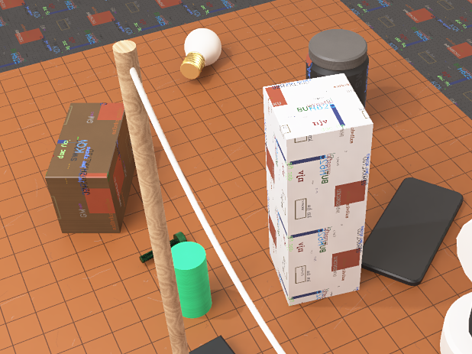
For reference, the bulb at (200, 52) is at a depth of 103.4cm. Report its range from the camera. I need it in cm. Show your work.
Depth ~ 103.4 cm (given)
There's nothing to calculate: the depth is 103.4 cm.
